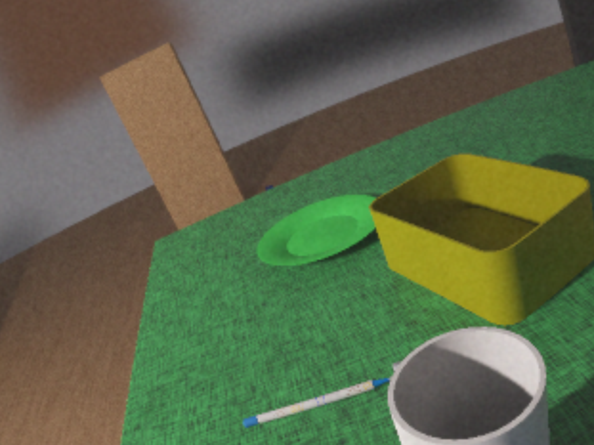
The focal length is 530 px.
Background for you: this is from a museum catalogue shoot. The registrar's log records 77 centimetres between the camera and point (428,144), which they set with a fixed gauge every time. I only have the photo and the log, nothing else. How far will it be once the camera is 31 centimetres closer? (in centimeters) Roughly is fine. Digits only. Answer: 46
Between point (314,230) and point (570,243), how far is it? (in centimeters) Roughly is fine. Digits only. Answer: 33
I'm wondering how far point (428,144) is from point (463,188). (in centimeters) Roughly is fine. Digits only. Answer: 25
